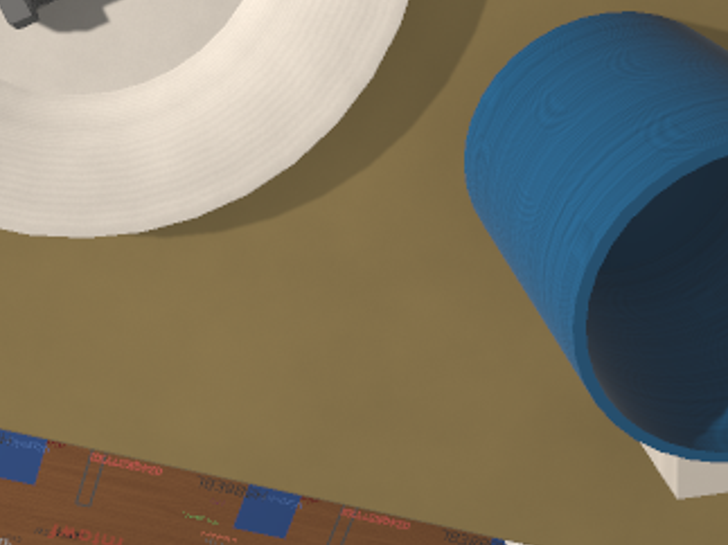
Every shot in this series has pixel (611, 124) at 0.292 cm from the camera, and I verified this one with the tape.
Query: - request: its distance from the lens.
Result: It looks closer to 0.292 m, so I'd double-check that 0.292 cm.
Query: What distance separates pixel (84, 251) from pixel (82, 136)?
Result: 0.043 m
